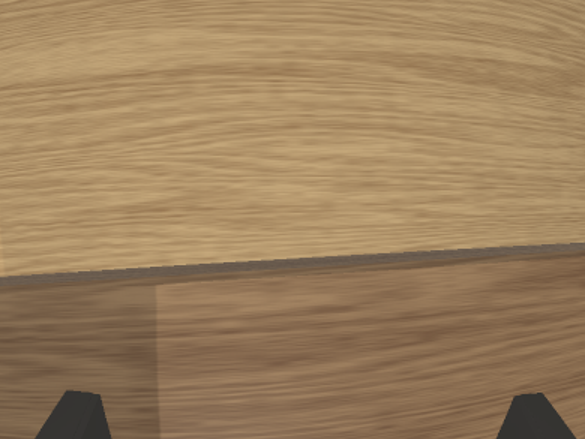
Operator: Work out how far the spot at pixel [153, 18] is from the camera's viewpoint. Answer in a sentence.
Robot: That's 0.819 meters.
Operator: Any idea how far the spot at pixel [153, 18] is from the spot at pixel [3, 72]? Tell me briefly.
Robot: roughly 0.313 meters
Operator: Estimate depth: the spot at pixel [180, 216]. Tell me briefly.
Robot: Approximately 0.834 meters.
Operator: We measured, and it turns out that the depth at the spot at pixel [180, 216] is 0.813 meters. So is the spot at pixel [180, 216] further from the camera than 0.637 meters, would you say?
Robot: Yes.
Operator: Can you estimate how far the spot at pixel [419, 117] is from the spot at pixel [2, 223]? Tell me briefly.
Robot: 0.815 meters
